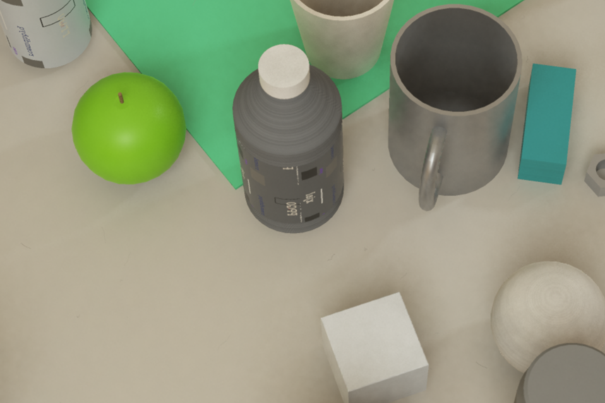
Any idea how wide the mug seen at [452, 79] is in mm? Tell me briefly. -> The physical width of the mug seen at [452, 79] comes out to 80 millimetres.
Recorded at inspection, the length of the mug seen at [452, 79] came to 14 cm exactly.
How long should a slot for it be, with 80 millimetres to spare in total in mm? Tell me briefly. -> That would be 220 millimetres.
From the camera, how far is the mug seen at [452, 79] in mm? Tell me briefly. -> The mug seen at [452, 79] is at a depth of 1118 millimetres.
